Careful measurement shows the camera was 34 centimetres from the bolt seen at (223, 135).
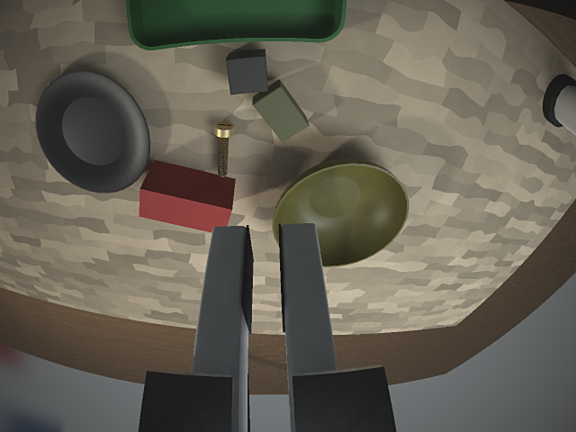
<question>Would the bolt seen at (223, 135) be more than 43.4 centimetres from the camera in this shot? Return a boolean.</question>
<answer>False</answer>
